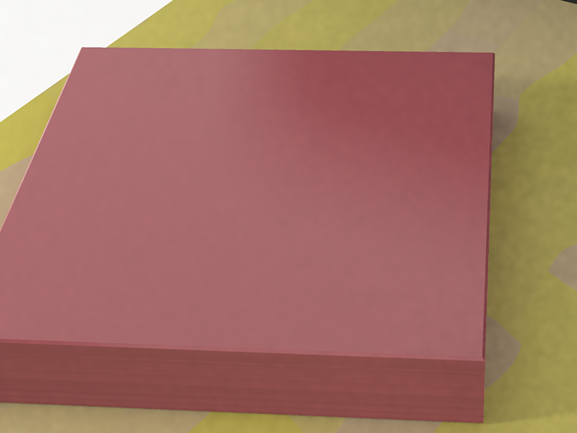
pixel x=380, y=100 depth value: 0.573 m
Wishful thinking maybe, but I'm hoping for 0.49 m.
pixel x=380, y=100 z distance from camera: 0.573 m
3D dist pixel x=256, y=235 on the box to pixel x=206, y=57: 0.117 m
